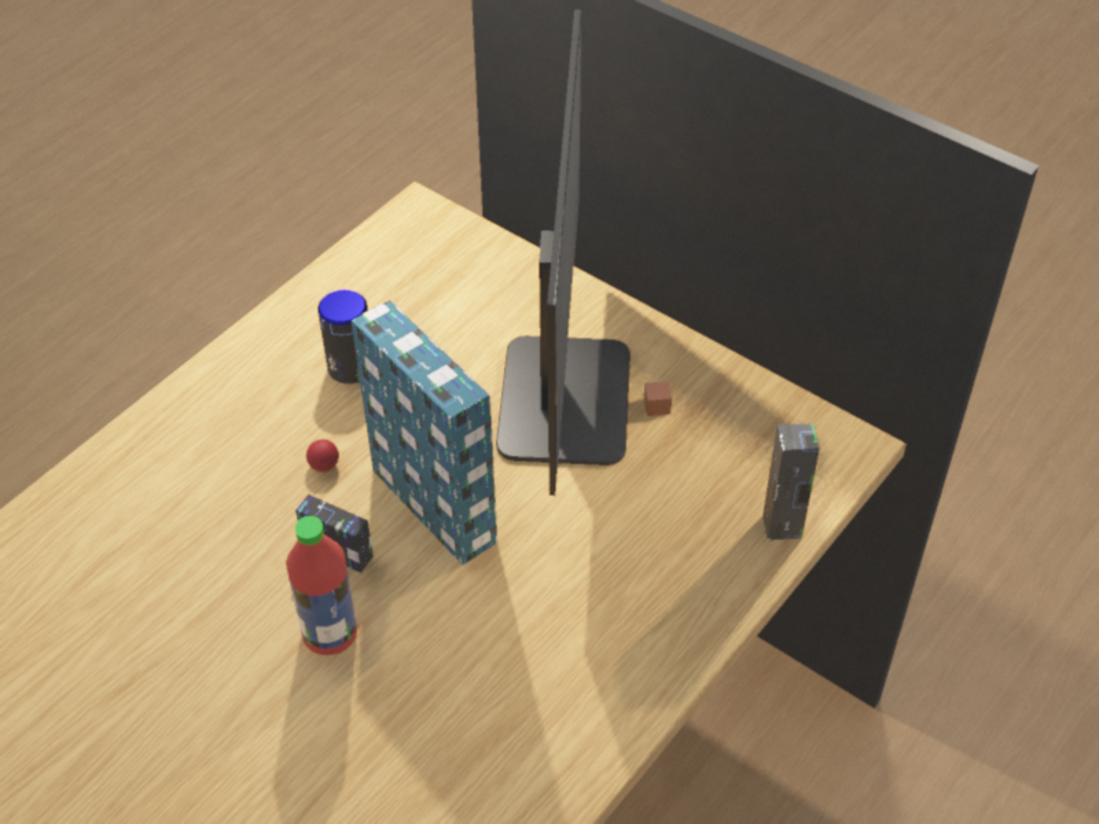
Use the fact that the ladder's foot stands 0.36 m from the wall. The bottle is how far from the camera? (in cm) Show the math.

Real size ≈ 6.4 cm
Edge pixels: (291, 590), (348, 580)
Size in pixels = √((348 - 291)² + (590 - 580)²) = 58 px
Focal length ≈ 1580 px
Distance from the camera = focal length · real size / size in pixels = 1580 · 6.4 / 58 = 174.3 cm
